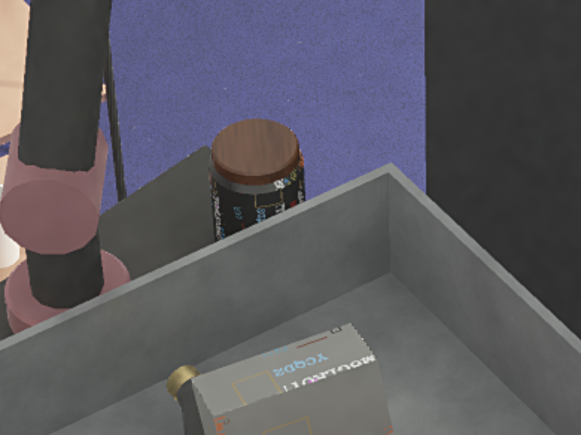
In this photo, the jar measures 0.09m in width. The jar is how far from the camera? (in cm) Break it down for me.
Actual span ~ 9.0 cm (from the question)
Edge pixels: (211, 182), (303, 175)
Span in the image = sqrt((303 - 211)**2 + (182 - 175)**2) = 92 px
Focal length ~ 2820 px
Distance from the camera = focal length * actual span / span in the image = 2820 * 9.0 / 92 = 275.9 cm
